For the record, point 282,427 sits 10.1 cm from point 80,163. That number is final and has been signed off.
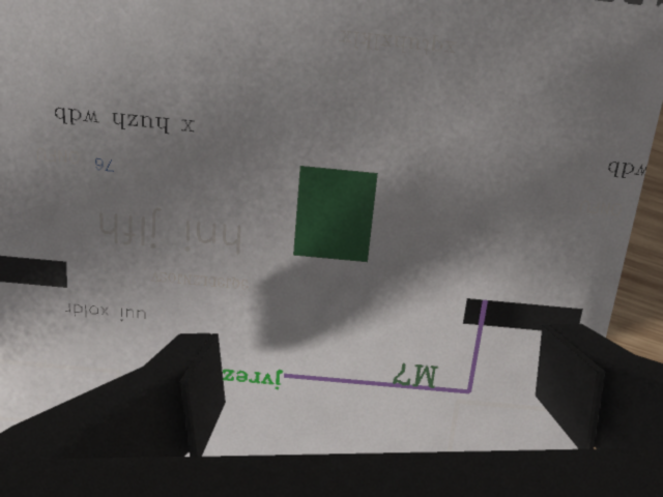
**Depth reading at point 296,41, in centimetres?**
The camera is 10.7 cm from point 296,41.

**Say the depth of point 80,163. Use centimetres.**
The camera is 11.3 cm from point 80,163.

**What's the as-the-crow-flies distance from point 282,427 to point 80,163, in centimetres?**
It comes to 10.1 cm.

